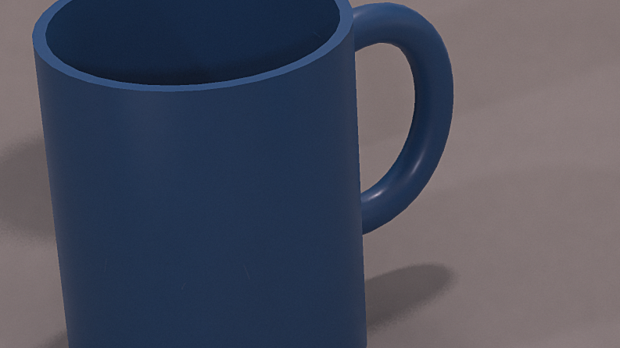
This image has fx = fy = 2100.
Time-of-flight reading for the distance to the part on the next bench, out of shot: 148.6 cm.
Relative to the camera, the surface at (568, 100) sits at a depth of 62.5 cm.
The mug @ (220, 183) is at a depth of 45.3 cm.
